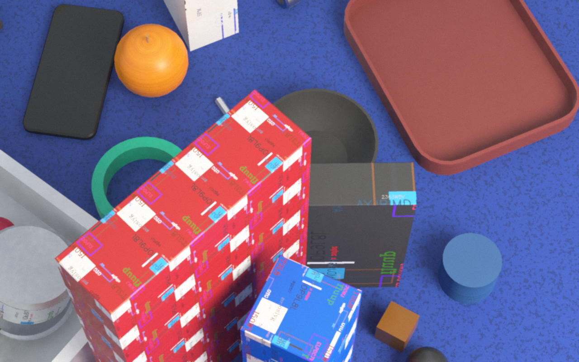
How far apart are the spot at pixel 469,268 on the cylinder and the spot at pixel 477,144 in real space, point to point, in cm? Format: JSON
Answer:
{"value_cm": 15.2}
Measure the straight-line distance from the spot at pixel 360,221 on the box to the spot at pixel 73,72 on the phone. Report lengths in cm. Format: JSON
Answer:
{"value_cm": 38}
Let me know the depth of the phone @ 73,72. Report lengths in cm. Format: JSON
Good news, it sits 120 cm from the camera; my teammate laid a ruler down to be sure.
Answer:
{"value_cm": 120}
